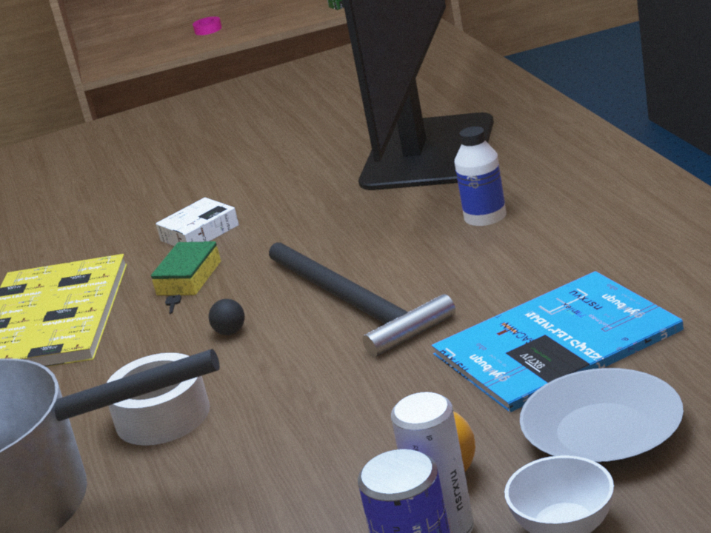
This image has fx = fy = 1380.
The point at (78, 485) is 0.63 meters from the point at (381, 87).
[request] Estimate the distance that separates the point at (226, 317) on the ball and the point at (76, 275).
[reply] The Euclidean distance from the point at (226, 317) on the ball to the point at (76, 275) measures 0.3 meters.
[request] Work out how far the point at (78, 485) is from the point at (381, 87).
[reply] The segment joining the point at (78, 485) and the point at (381, 87) has a length of 0.63 meters.
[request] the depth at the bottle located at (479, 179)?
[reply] Measured from the camera, the bottle located at (479, 179) is 1.71 meters away.
